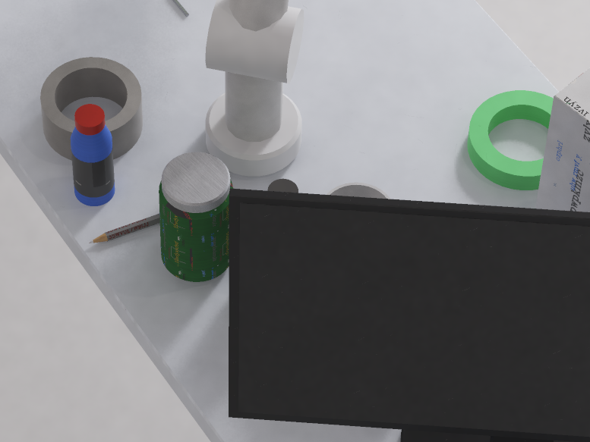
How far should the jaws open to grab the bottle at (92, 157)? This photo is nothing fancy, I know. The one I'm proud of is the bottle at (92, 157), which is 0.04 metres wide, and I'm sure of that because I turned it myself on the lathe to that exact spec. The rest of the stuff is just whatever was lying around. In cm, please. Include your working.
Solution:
Real span ≈ 4.0 cm (as stated)
No estimate is needed, so the answer is 4.0 cm.
